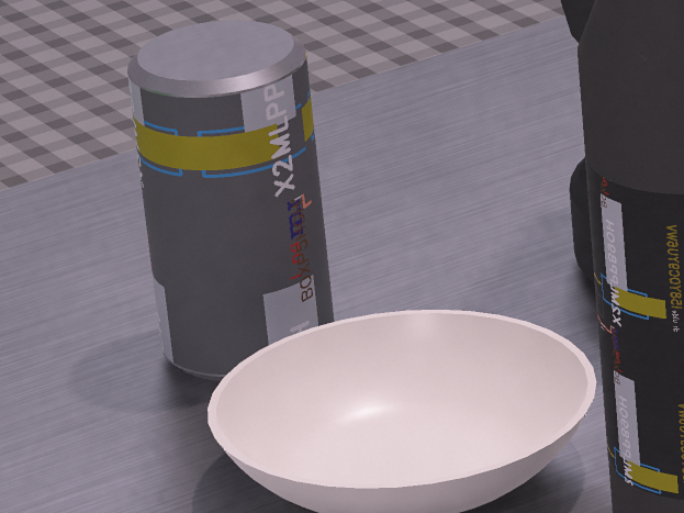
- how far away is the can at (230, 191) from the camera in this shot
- 1.54m
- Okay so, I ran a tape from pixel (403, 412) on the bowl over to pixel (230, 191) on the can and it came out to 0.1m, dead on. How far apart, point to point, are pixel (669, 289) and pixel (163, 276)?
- 0.28m
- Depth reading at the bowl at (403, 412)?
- 1.49m
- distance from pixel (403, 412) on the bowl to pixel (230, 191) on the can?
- 0.1m
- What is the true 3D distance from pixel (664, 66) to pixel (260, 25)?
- 0.28m
